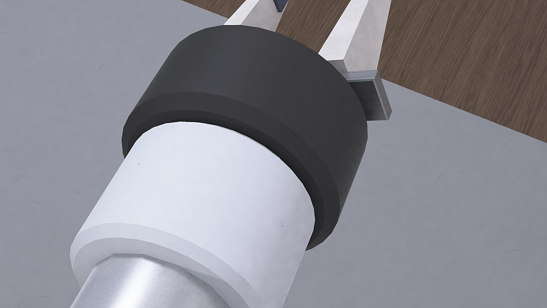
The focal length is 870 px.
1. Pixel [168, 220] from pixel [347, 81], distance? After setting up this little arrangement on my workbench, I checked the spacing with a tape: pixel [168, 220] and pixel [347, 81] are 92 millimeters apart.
92 millimeters
